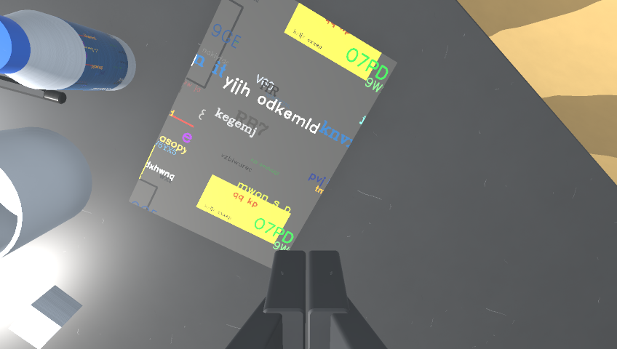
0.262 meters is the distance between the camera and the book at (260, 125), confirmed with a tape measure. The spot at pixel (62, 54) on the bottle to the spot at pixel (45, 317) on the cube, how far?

0.211 meters

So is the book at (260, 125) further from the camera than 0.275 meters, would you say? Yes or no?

no

